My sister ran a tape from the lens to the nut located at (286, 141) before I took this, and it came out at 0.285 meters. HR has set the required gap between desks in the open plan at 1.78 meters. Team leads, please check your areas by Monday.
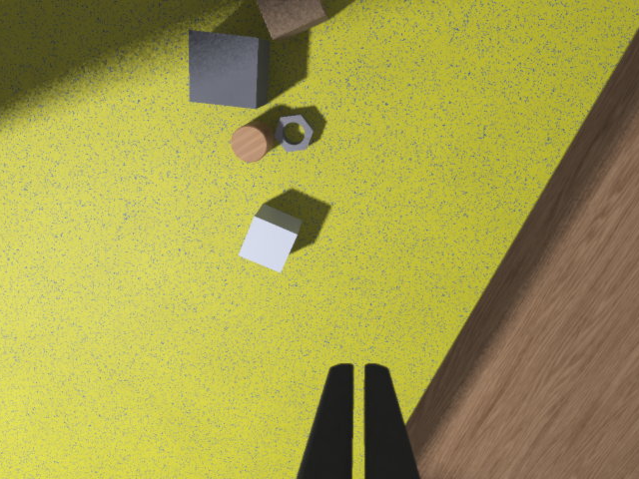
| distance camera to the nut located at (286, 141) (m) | 0.285 |
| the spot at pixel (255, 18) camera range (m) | 0.272 |
